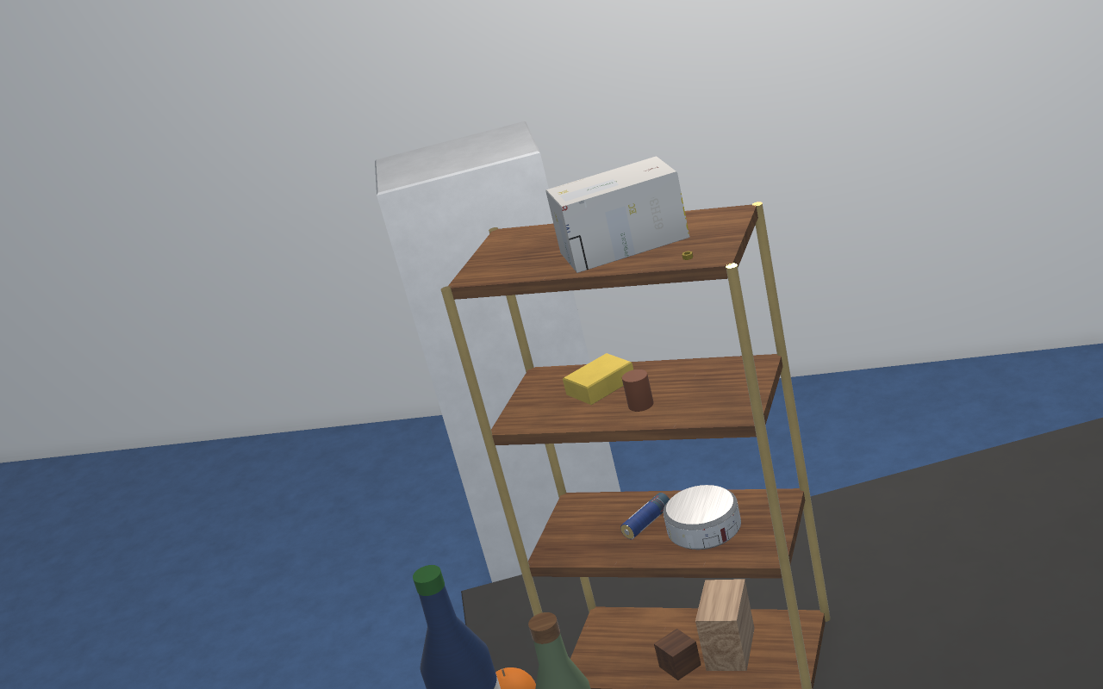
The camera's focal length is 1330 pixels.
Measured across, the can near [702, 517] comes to 0.08 metres.
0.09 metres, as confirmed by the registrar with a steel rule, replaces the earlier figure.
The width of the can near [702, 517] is 0.09 metres.
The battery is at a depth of 1.66 metres.
